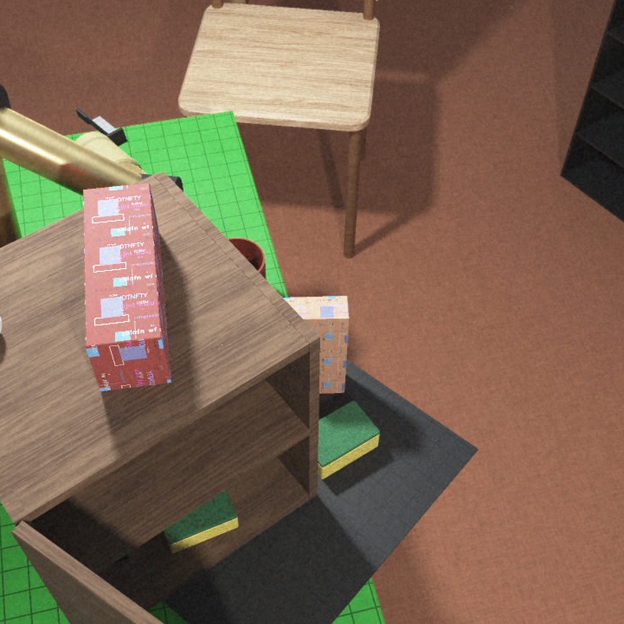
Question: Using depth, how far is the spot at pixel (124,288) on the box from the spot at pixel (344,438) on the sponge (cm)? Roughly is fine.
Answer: 46 centimeters

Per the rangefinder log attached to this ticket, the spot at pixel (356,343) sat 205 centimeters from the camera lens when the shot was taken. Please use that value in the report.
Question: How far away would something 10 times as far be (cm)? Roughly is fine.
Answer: 2050 centimeters

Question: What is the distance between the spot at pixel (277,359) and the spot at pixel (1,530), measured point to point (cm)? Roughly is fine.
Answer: 48 centimeters

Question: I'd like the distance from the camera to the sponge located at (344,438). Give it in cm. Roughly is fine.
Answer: 113 centimeters

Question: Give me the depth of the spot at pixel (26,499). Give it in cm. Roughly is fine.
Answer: 75 centimeters

